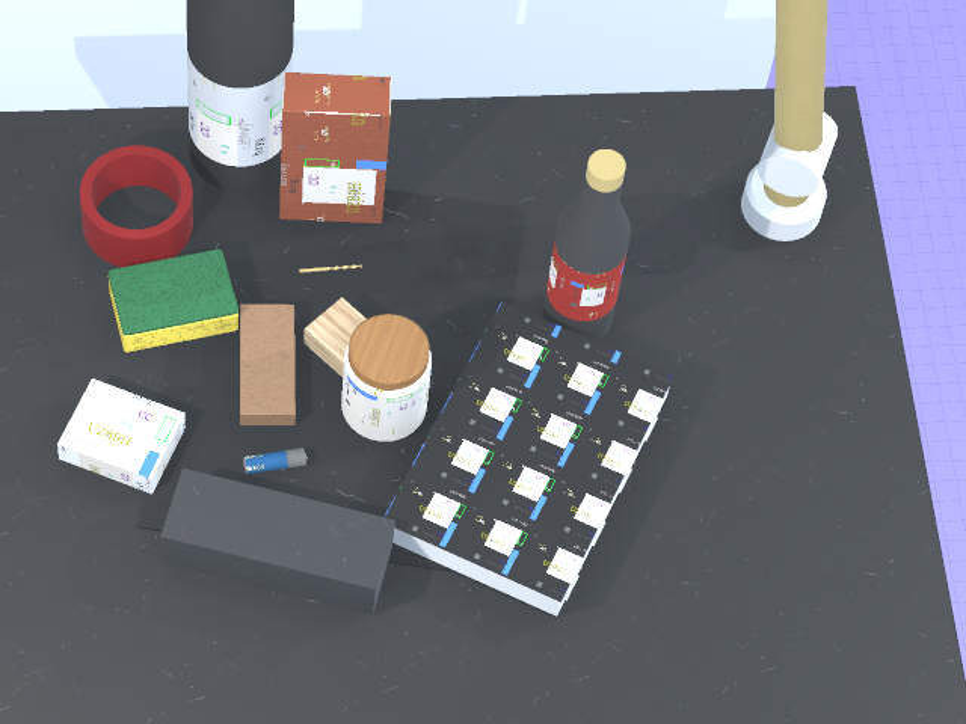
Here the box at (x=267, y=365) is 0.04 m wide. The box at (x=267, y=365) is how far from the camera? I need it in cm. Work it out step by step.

Actual size ≈ 4.0 cm (as stated)
Edges: (240, 365), (293, 365)
Size in pixels = 293 − 240 = 53 px
Focal length ≈ 2930 px
Distance = focal length × actual size / size in pixels = 2930 × 4.0 / 53 = 221.1 cm
